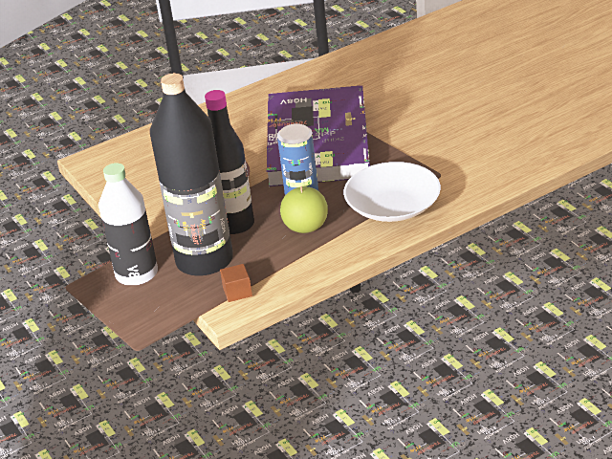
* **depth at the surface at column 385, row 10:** 459 cm
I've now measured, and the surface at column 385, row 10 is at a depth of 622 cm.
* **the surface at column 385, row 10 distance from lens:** 622 cm
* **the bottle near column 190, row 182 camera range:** 253 cm
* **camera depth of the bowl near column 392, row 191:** 283 cm
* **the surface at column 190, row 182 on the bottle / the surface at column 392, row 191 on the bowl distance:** 50 cm
